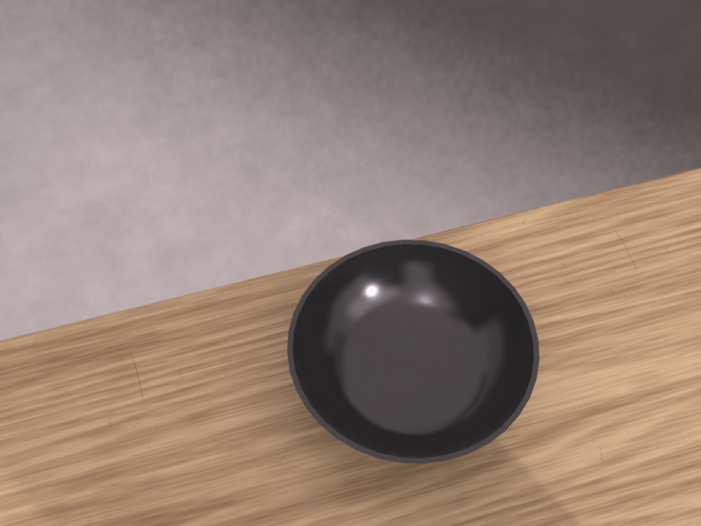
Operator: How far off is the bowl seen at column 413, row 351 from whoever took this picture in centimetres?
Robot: 69 cm.
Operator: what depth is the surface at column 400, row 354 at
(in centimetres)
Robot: 68.9 cm.
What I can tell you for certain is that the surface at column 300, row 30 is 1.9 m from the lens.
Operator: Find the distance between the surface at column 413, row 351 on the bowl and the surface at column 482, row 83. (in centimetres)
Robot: 126.5 cm.
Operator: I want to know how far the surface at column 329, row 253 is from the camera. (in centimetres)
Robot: 168.6 cm.
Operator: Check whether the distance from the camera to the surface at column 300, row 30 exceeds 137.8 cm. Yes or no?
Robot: Yes.
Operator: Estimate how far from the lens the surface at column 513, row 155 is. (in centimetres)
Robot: 177.6 cm.
